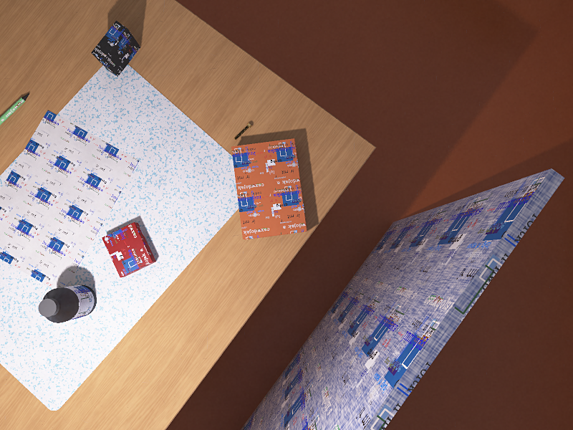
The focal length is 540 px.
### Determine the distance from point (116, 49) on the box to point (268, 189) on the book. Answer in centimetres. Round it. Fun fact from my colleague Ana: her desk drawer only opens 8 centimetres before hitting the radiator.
38 centimetres.

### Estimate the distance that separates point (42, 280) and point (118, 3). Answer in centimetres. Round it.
57 centimetres.

